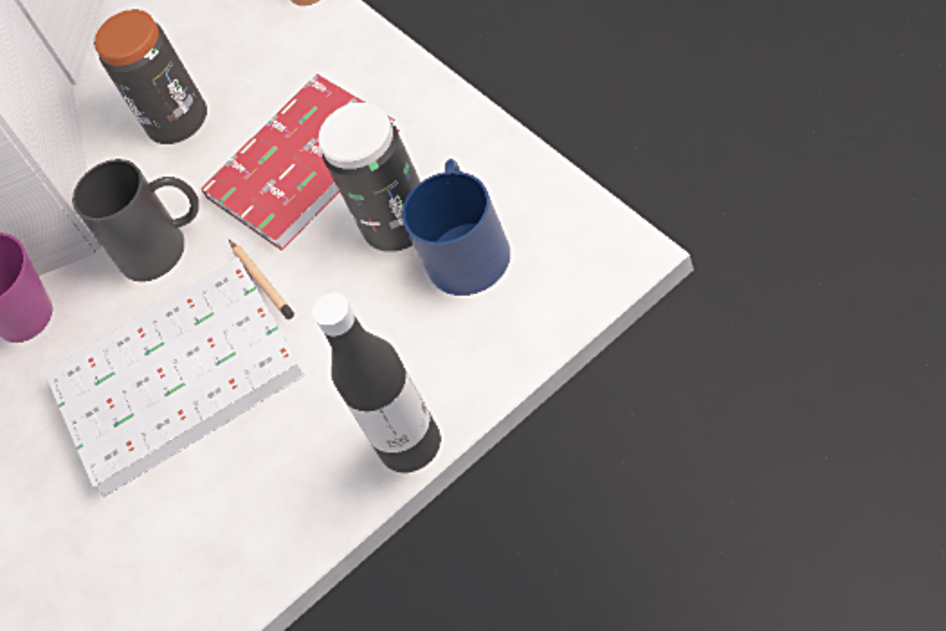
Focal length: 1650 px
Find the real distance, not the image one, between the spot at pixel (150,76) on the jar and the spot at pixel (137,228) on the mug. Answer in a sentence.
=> The segment joining the spot at pixel (150,76) on the jar and the spot at pixel (137,228) on the mug has a length of 0.17 m.
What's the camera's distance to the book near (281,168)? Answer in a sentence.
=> In camera coordinates, the book near (281,168) has a depth of 1.71 m.
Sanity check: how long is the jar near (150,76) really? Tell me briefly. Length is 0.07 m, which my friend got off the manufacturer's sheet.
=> Along its longest axis, the jar near (150,76) measures 0.07 m.
